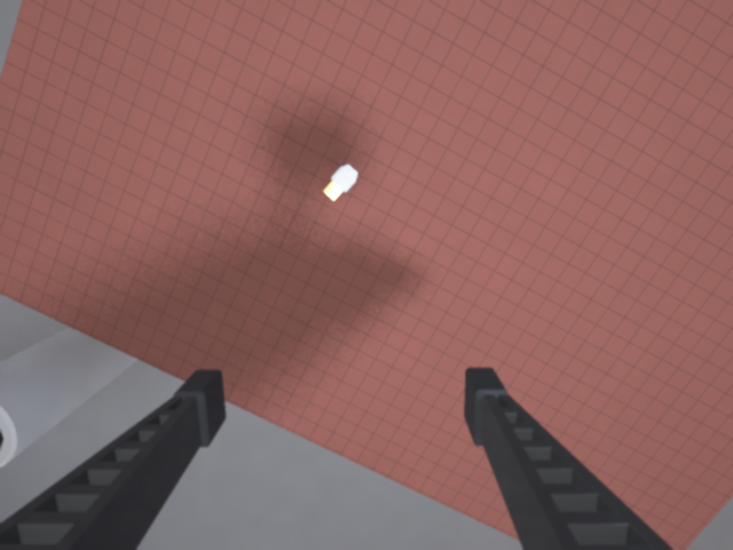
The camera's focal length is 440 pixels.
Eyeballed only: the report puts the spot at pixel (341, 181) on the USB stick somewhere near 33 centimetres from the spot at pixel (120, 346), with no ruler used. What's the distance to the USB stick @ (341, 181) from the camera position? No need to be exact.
36 centimetres
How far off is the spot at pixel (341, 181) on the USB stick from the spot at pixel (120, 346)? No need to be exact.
26 centimetres
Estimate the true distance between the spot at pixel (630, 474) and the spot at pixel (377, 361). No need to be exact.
27 centimetres
